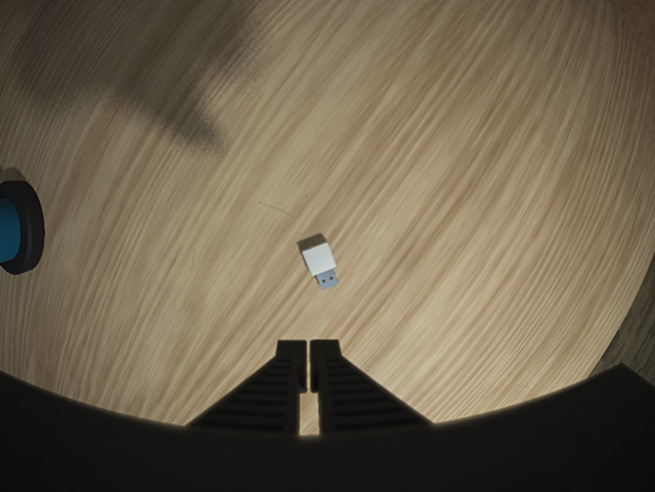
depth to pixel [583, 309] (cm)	22.3
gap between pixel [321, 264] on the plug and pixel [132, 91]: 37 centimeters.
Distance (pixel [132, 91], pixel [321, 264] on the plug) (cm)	37
